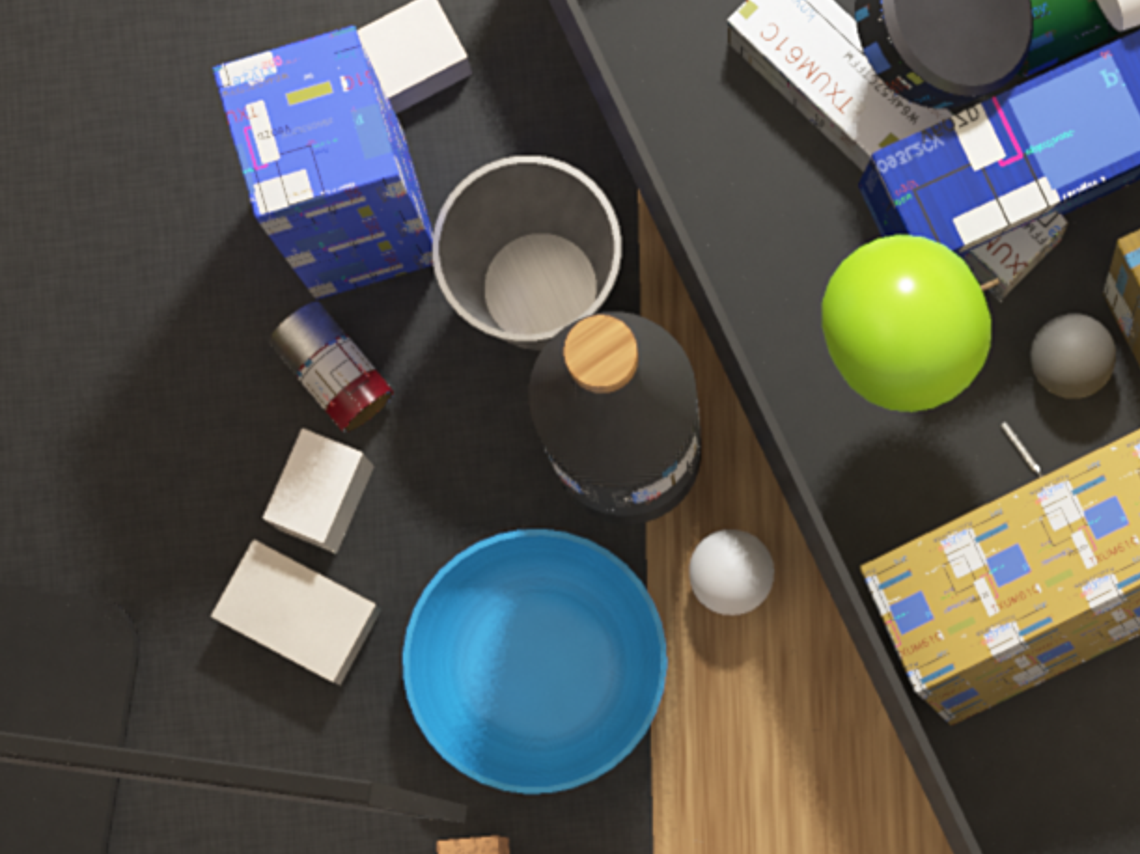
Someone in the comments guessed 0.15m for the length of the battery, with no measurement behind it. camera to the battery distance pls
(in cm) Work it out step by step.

Physical span ≈ 6.5 cm
Opposite edges: (290, 318), (373, 417)
Span in pixels = √((373 − 290)² + (417 − 318)²) = 129 px
Focal length ≈ 3040 px
Depth = focal length × physical span / span in pixels = 3040 × 6.5 / 129 = 153.2 cm
